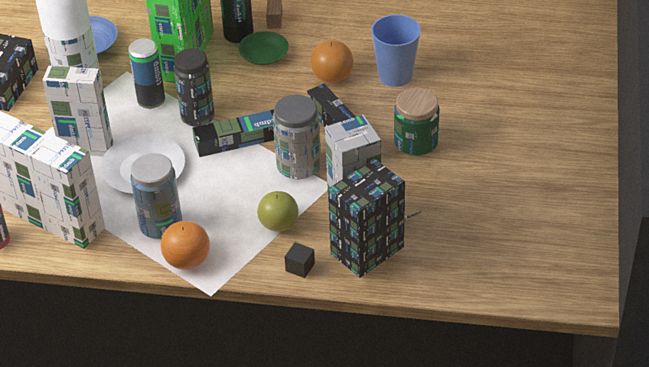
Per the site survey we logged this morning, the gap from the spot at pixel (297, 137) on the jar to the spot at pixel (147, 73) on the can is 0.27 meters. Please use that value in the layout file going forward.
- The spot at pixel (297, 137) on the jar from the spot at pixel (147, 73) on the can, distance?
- 0.27 meters
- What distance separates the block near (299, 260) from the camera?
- 1.78 meters
